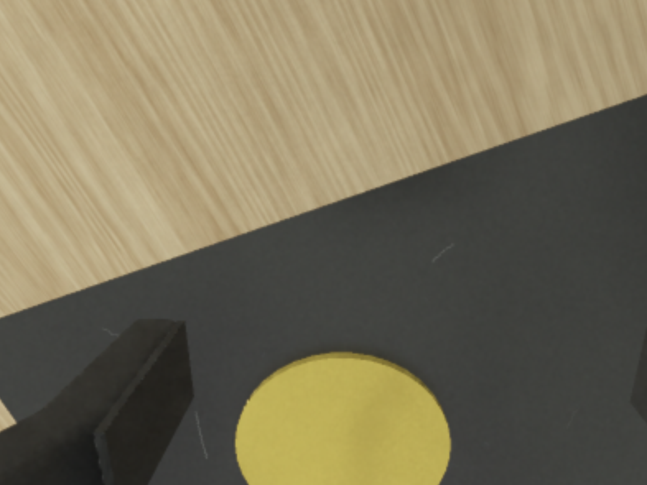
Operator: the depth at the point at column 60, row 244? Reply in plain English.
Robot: The point at column 60, row 244 sits 202 mm from the camera.
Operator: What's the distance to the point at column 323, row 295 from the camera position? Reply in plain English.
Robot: The range from the camera to the point at column 323, row 295 is 200 mm.
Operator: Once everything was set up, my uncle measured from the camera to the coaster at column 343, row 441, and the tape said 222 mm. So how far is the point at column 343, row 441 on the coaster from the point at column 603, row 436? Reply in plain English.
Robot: The direct distance between the point at column 343, row 441 on the coaster and the point at column 603, row 436 works out to 124 mm.
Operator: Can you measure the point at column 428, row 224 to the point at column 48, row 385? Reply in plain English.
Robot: From the point at column 428, row 224 to the point at column 48, row 385 it is 187 mm.
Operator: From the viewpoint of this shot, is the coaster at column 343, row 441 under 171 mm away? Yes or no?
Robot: No.
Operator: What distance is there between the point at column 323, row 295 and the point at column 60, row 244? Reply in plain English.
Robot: The straight-line distance between the point at column 323, row 295 and the point at column 60, row 244 is 110 mm.
